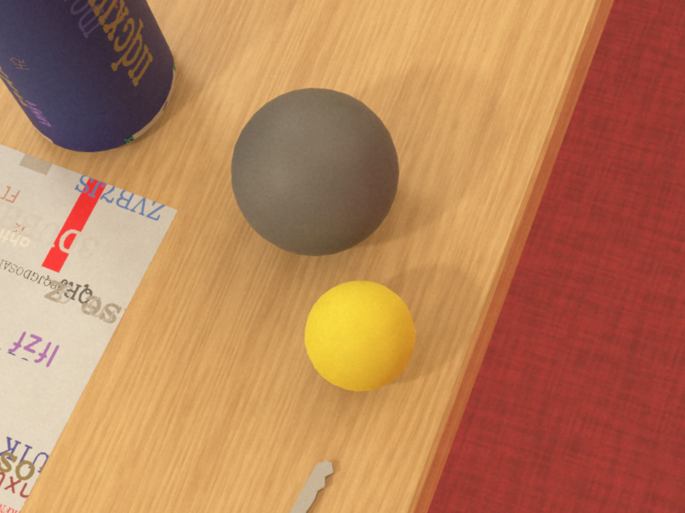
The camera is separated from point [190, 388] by 670 mm.
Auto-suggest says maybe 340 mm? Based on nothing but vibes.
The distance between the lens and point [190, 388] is 670 mm.
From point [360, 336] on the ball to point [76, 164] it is 170 mm.
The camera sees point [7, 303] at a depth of 698 mm.
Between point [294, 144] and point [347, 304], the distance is 64 mm.
